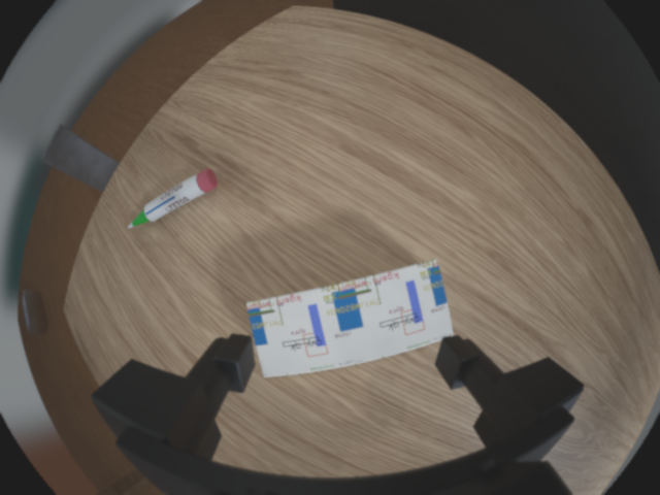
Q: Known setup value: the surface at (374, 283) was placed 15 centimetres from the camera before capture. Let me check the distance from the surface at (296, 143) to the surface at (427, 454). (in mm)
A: Roughly 352 millimeters
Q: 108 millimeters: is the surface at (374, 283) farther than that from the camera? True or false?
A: True
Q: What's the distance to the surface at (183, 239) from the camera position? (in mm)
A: Roughly 213 millimeters
